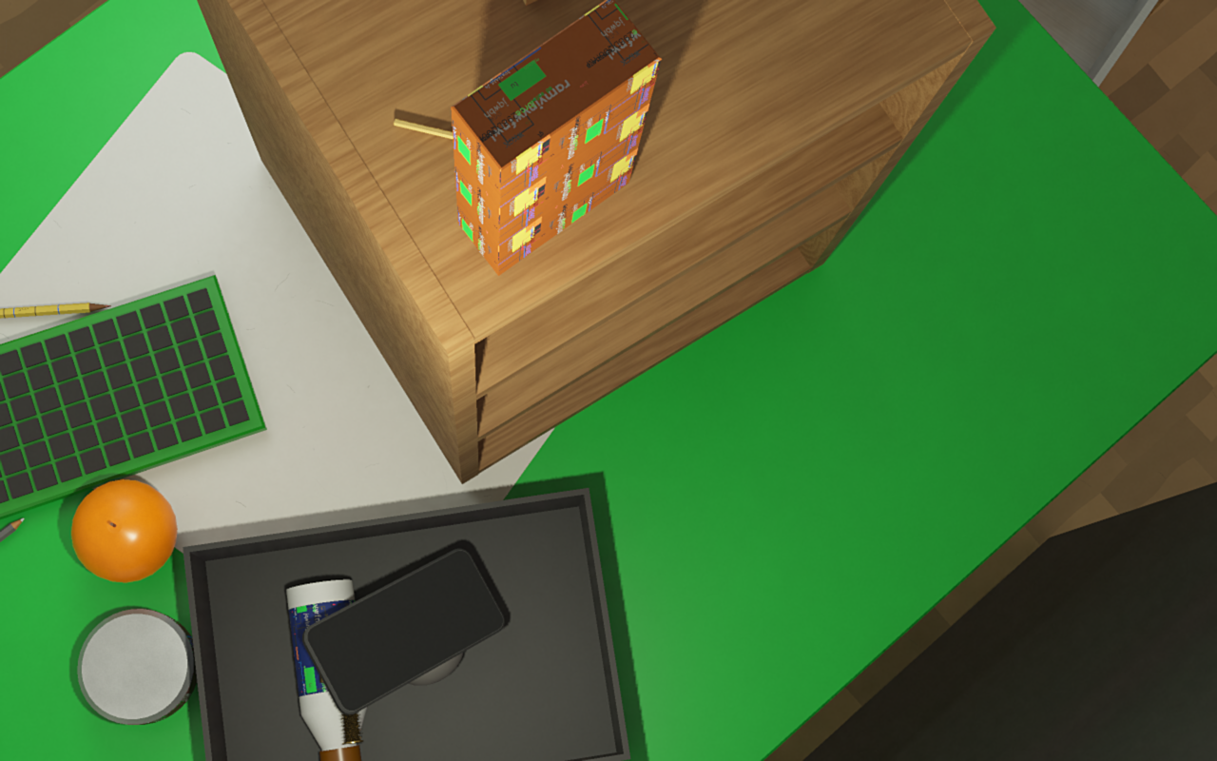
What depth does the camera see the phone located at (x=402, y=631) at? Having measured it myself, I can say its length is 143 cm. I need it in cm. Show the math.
143 cm can't be right, so I'll go by the picture.
Actual size ≈ 14.3 cm
Opposite edges: (321, 675), (487, 585)
Size in pixels = sqrt((487 - 321)^2 + (675 - 585)^2) = 189 px
Focal length ≈ 1700 px
Depth = focal length * actual size / size in pixels = 1700 * 14.3 / 189 = 128.6 cm
